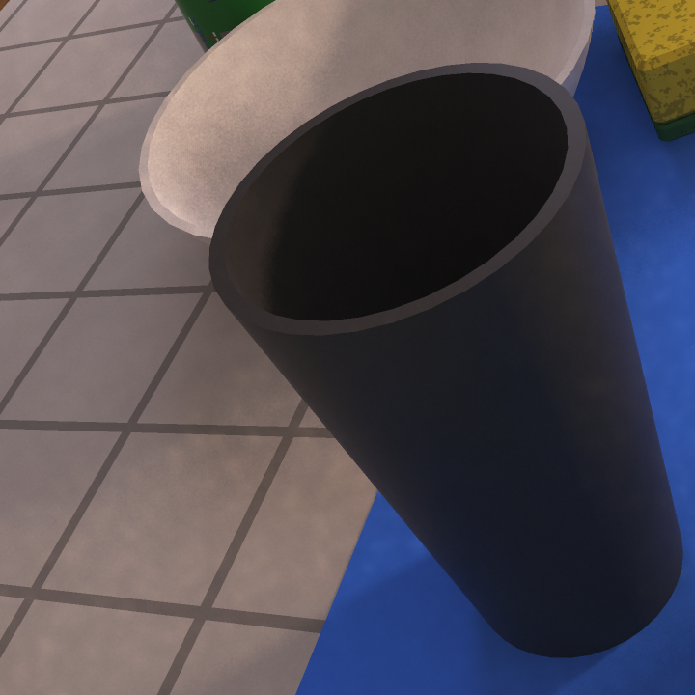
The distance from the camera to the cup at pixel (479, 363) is 0.198m.
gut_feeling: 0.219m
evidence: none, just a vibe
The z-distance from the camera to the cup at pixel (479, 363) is 0.198m.
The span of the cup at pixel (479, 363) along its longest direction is 0.116m.
